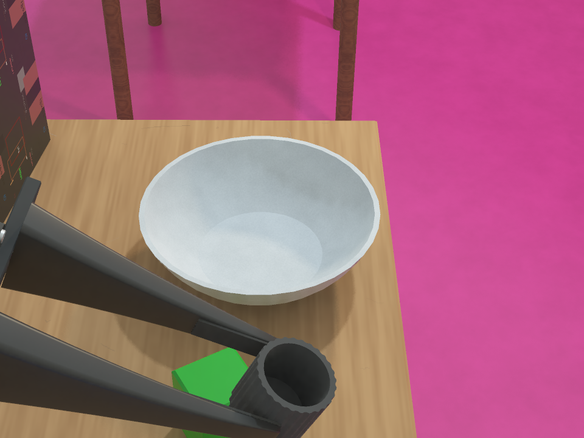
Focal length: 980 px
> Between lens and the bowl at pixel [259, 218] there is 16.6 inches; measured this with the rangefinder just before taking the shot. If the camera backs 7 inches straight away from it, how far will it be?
23.6 inches
